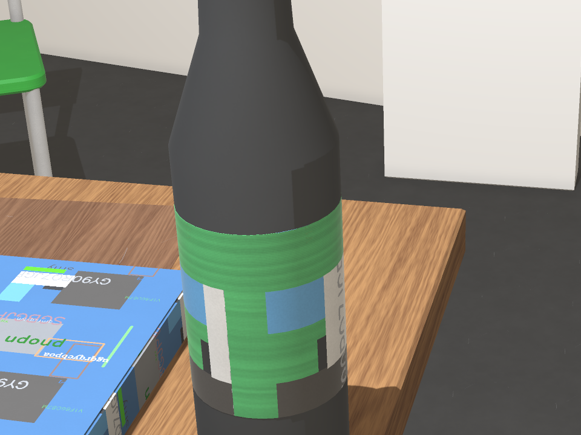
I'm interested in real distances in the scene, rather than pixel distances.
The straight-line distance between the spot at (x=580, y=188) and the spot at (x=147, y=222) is 224.9 centimetres.
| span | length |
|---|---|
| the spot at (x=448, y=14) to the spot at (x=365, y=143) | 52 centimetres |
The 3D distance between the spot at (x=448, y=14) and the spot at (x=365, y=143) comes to 52 centimetres.
